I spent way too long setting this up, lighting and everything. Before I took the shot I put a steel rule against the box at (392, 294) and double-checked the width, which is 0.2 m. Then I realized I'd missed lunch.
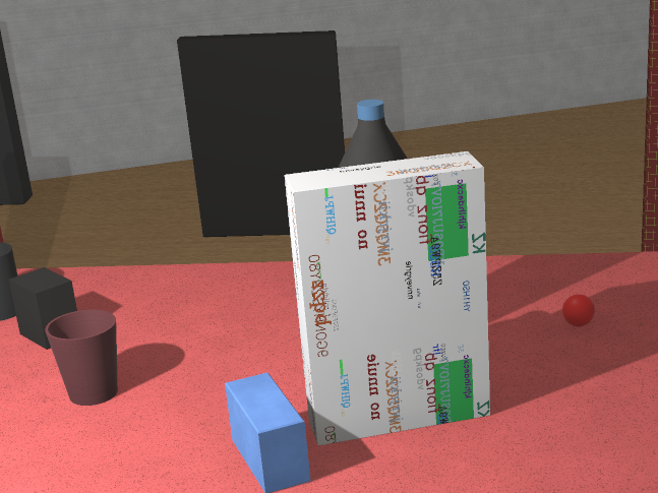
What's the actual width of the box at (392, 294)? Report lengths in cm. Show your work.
Physical size ≈ 20.0 cm, as given
No estimate is needed, so the answer is 20.0 cm.
